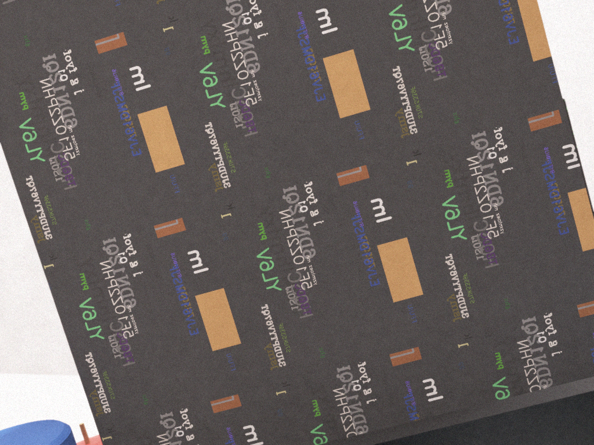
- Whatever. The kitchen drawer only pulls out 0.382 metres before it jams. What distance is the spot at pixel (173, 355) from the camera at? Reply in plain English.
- Roughly 0.362 metres.
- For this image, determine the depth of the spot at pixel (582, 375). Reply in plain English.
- I'd say 0.352 metres.
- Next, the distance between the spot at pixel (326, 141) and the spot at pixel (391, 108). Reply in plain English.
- Looks like 0.025 metres.
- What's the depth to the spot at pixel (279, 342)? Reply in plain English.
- 0.358 metres or so.
